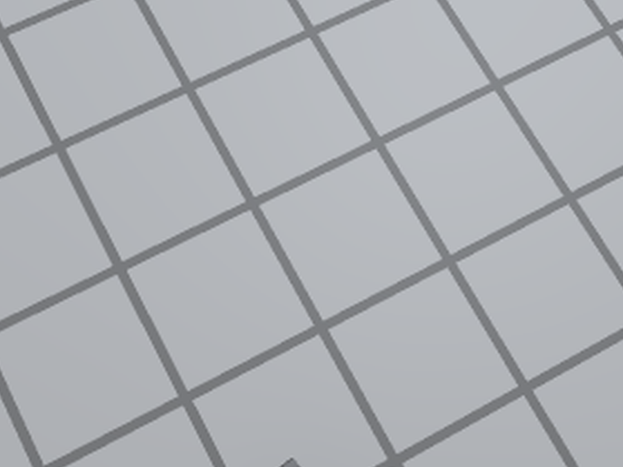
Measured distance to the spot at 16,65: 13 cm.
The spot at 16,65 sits 13 cm from the camera.
